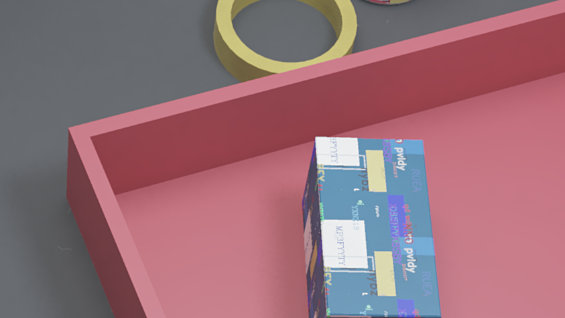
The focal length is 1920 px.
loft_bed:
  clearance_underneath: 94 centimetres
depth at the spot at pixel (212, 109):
118 centimetres
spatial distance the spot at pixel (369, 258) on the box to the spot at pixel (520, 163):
19 centimetres
